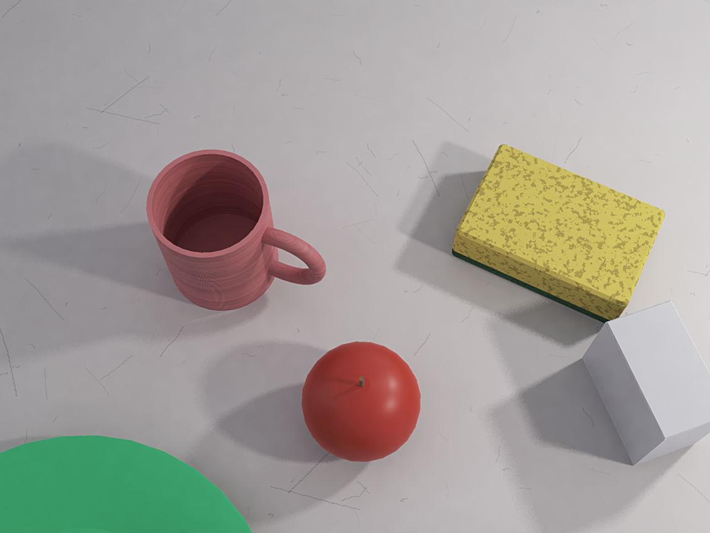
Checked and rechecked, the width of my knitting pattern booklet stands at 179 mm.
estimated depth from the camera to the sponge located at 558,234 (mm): 578
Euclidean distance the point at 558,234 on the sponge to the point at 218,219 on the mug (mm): 214
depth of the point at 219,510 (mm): 527
